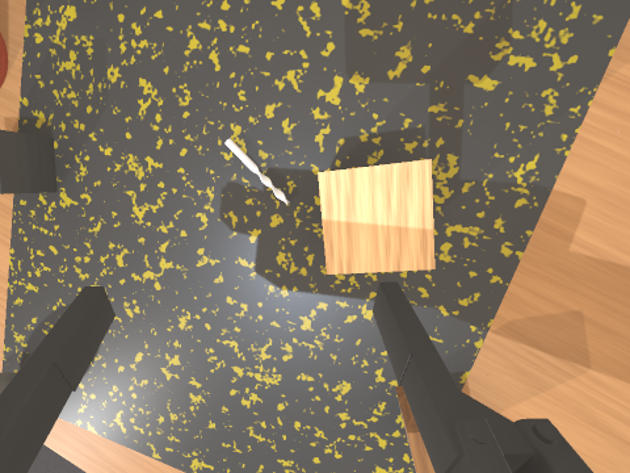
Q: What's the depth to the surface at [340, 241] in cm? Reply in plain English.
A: The range from the camera to the surface at [340, 241] is 13.5 centimetres.
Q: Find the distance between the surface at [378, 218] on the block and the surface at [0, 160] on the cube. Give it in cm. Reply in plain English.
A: The segment joining the surface at [378, 218] on the block and the surface at [0, 160] on the cube has a length of 23.3 centimetres.
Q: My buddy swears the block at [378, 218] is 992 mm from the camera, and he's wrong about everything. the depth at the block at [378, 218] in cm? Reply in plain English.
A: Seen from the camera, the block at [378, 218] lies at a depth of 13.3 centimetres.
